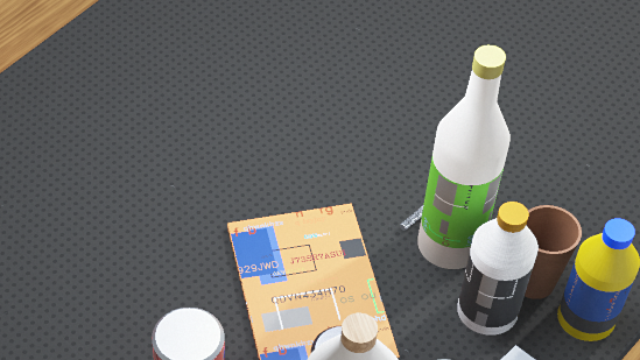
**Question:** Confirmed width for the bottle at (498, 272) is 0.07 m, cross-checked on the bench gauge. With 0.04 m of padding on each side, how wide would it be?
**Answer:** Going by the figure you gave, it's 0.15 m.

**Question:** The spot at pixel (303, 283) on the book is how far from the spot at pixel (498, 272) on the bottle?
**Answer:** I get 0.25 m.

